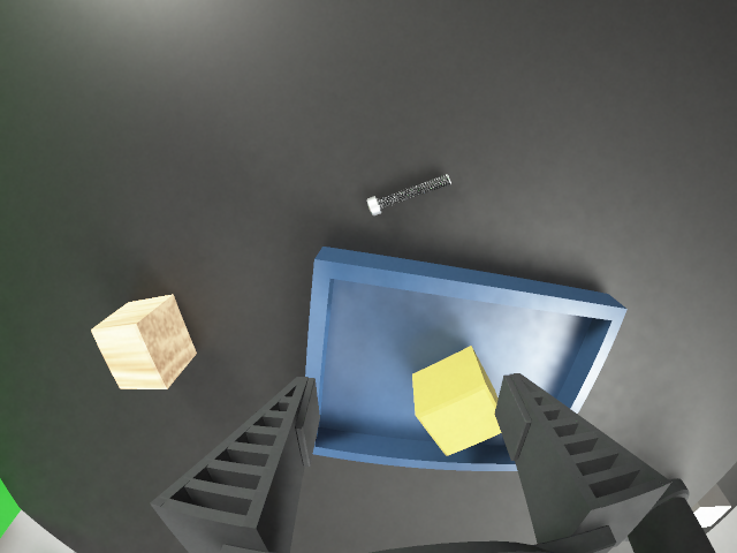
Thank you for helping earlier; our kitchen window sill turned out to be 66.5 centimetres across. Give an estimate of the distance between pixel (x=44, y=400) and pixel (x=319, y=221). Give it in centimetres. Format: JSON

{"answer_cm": 33.8}

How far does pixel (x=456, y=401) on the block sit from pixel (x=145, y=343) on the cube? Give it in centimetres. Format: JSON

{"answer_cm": 14.3}

